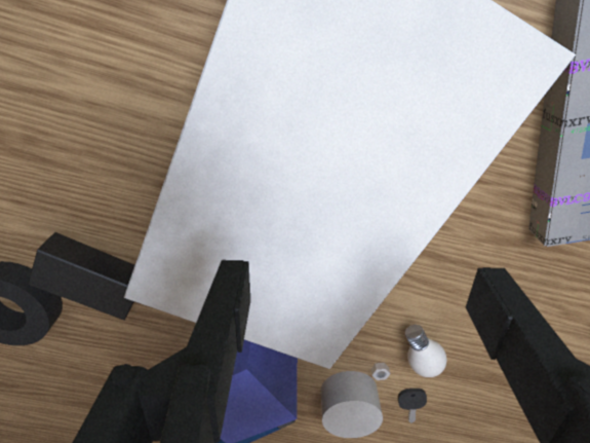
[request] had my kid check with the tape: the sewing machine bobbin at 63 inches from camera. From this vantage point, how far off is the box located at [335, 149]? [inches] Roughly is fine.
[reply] 7
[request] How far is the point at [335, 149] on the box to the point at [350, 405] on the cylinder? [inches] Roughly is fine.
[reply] 9
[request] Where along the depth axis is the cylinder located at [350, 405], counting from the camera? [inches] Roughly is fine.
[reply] 12
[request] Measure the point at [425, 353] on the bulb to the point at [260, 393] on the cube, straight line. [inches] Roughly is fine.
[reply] 5
